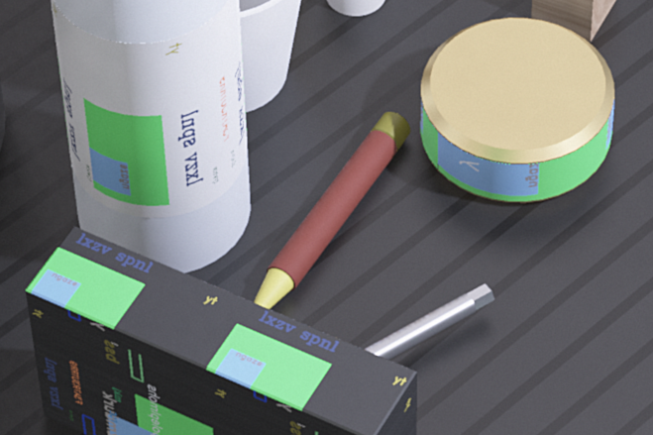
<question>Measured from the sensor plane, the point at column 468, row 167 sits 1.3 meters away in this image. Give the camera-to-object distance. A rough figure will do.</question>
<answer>1.3 meters</answer>
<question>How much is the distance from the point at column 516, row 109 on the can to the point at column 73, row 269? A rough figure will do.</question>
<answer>0.2 meters</answer>
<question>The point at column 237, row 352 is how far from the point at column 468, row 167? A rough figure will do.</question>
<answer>0.2 meters</answer>
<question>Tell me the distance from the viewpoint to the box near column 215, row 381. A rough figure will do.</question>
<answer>1.2 meters</answer>
